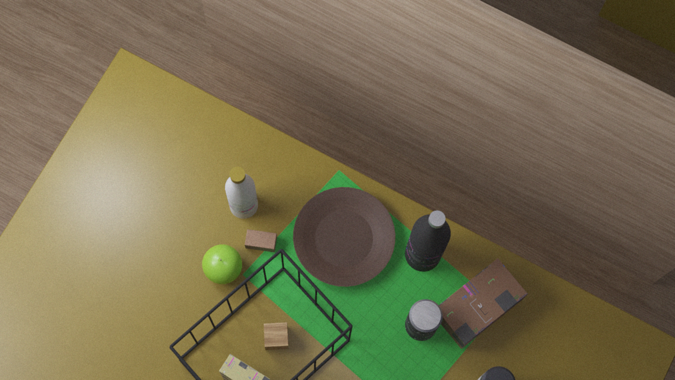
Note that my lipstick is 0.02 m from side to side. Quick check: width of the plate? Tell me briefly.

0.21 m, roughly.

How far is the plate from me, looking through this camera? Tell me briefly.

Roughly 2.53 m.

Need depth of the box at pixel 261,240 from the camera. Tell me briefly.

It's about 2.49 m away.

